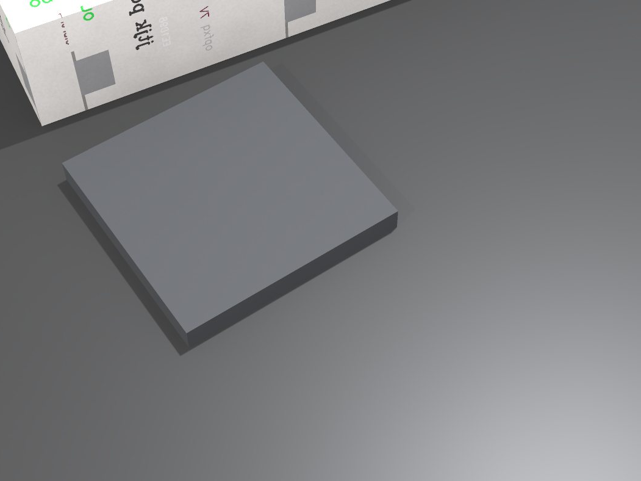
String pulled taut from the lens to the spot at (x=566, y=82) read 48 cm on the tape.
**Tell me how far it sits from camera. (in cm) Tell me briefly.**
From what you told me, 48 centimetres.

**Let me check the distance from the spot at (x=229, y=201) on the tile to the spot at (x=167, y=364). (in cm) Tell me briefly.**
Straight line: 6.3 centimetres.

